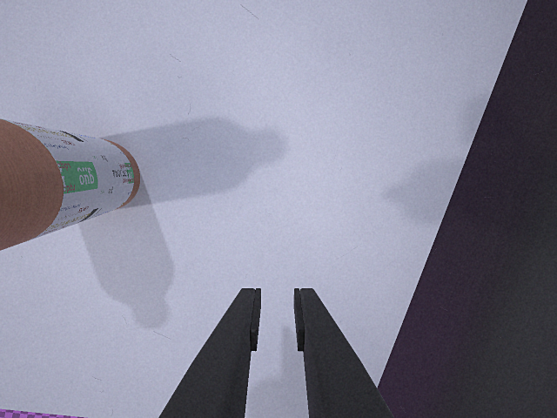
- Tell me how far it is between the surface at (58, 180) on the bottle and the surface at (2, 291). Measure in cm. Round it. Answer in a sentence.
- It comes to 20 cm.
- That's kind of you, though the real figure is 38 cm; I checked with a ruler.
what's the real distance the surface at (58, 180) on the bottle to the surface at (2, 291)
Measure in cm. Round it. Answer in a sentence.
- That's given as 38 cm.
